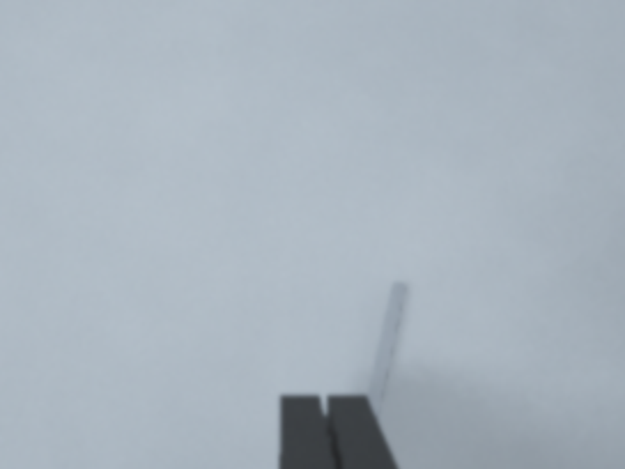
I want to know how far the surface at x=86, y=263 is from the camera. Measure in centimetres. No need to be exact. 13cm
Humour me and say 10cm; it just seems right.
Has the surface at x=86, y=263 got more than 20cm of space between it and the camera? no
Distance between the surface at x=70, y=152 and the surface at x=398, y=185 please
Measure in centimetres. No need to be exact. 7cm
